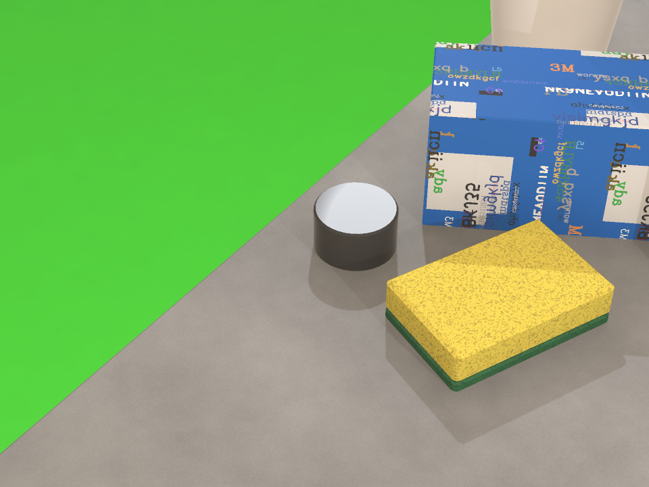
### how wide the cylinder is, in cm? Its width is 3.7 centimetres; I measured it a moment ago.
No need to estimate: it's 3.7 centimetres.

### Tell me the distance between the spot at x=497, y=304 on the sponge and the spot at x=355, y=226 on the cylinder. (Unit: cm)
7.4 centimetres

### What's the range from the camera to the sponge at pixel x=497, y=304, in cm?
It's 50.6 centimetres away.

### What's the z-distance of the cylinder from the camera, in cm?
It's 54.1 centimetres away.

